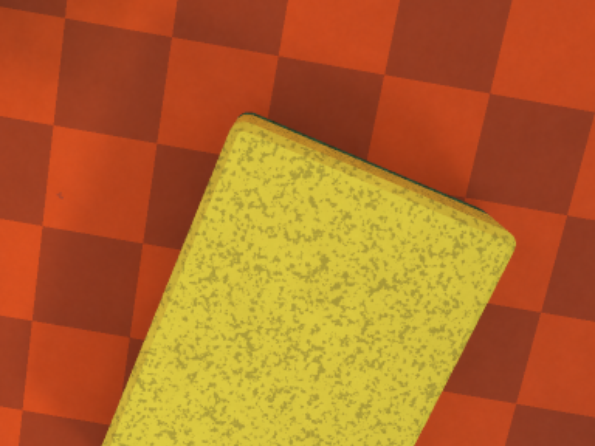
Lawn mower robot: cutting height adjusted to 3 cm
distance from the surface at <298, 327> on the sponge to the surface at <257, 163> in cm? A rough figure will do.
4
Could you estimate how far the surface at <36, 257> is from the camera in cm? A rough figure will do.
22
